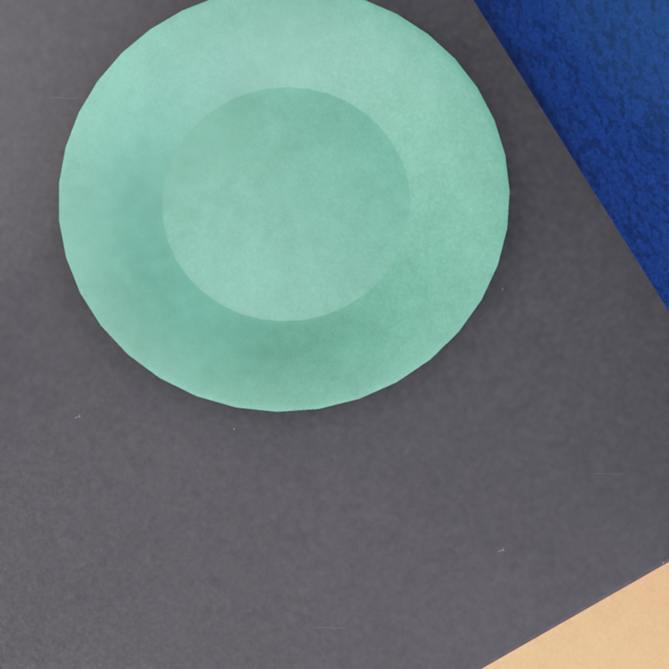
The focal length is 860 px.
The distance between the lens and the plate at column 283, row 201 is 45.3 cm.
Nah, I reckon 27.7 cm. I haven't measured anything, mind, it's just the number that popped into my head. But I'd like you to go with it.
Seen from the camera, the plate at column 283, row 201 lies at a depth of 45.3 cm.
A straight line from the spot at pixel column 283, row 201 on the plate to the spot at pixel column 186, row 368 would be 10.3 cm long.
